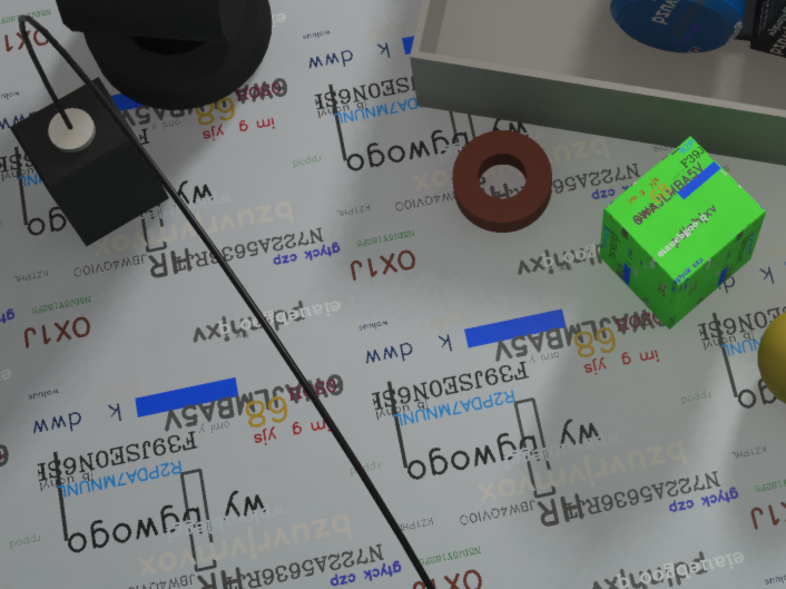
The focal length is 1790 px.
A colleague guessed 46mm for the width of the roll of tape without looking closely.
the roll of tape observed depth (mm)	1180
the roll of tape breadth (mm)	64
